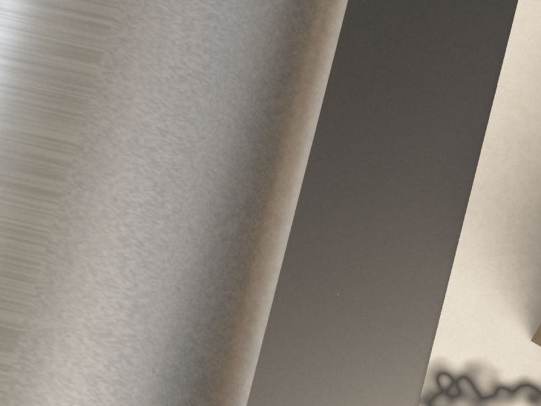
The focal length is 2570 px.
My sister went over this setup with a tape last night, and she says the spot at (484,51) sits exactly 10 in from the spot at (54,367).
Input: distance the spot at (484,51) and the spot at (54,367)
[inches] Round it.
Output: 10 in
